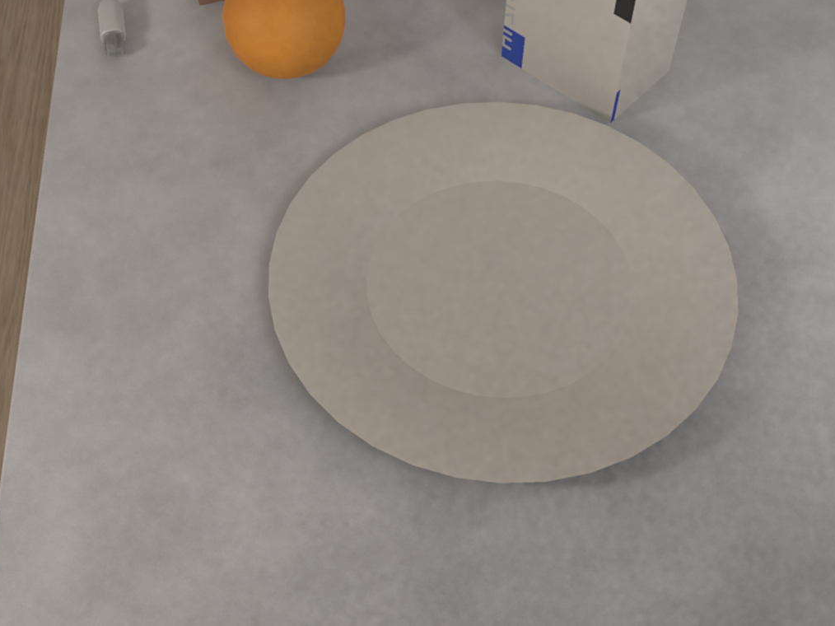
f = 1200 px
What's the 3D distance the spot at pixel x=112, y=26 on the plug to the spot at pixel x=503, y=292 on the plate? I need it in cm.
approximately 33.6 centimetres
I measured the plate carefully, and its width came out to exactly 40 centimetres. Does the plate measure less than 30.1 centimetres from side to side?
no
